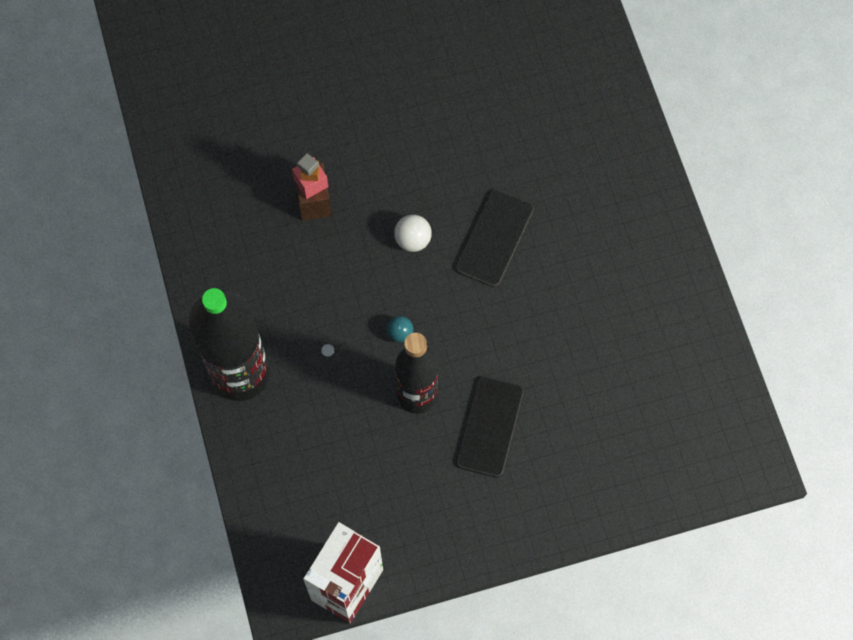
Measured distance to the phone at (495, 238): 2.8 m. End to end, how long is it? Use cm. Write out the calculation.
Depth = 280.0 cm, as given
Endpoints: (475, 280), (514, 196)
Span in pixels = √((514 − 475)² + (280 − 196)²) = 93 px
Focal length ≈ 1640 px
True span = depth × span in pixels ÷ focal length = 280.0 × 93 ÷ 1640 = 15.9 cm
